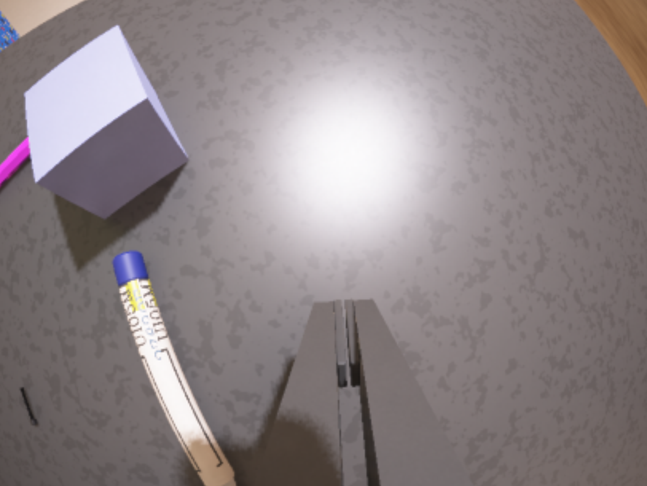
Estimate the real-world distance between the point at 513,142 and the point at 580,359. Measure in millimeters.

138 mm

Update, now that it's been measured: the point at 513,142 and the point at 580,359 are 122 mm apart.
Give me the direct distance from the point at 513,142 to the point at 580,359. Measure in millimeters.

122 mm

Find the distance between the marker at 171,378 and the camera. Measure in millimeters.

97 mm

